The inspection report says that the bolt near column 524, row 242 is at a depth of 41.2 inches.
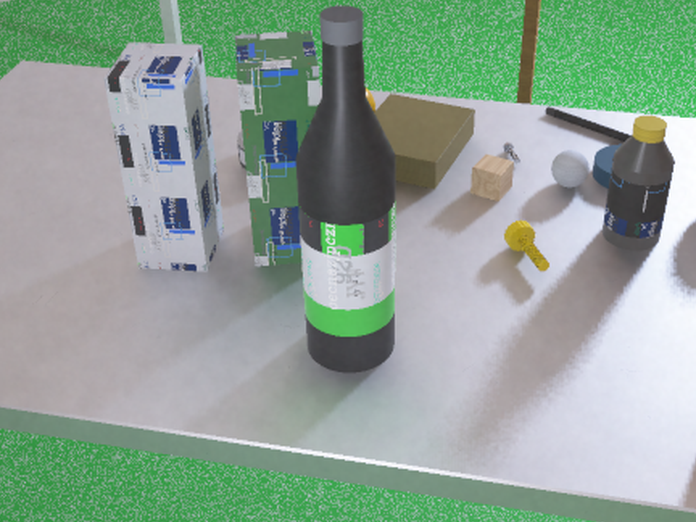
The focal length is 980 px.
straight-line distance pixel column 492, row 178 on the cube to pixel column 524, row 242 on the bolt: 4.7 inches
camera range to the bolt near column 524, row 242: 41.2 inches
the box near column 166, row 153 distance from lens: 38.1 inches
